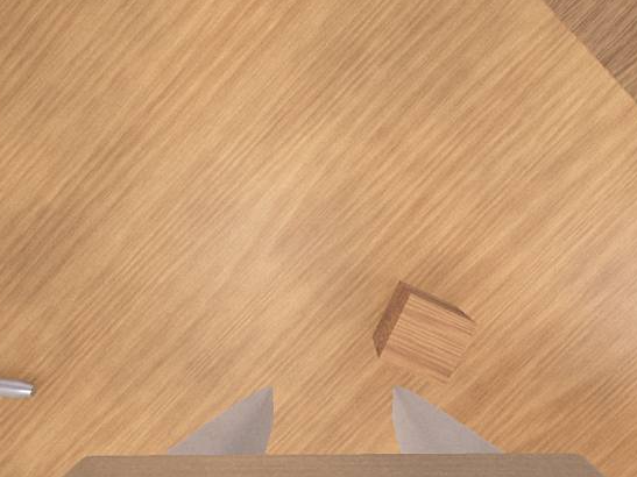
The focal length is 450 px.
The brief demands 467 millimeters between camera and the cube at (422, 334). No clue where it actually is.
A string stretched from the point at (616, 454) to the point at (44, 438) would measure 303 millimeters.
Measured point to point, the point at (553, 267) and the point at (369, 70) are 134 millimeters apart.
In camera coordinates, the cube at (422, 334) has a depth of 195 millimeters.
